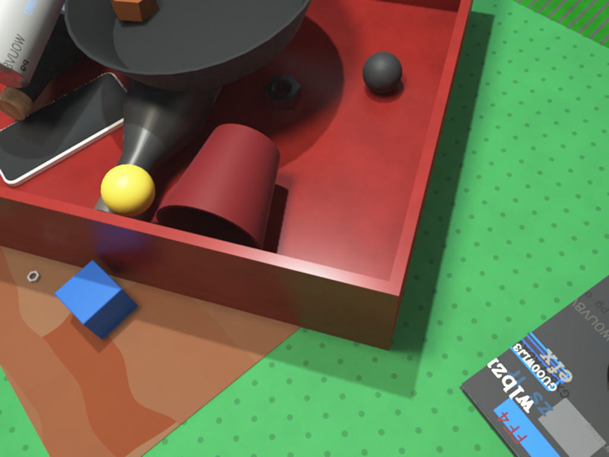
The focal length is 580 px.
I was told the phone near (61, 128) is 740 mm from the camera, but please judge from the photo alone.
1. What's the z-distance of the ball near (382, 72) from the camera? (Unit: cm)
56 centimetres
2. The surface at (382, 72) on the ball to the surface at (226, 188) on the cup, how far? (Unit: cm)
21.3 centimetres
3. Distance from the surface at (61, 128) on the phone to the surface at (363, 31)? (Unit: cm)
33.7 centimetres
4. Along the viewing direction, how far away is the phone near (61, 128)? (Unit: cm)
59.2 centimetres
